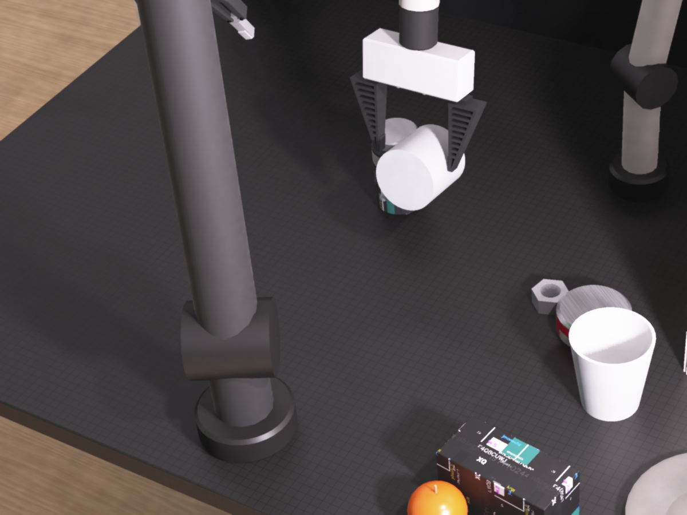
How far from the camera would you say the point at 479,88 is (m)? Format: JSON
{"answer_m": 2.1}

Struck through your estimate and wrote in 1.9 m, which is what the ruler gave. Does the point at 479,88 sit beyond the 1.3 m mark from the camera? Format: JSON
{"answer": true}

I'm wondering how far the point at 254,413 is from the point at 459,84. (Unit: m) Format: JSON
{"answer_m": 0.4}

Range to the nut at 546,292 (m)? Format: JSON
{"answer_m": 1.6}

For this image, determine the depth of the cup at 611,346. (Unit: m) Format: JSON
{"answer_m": 1.5}

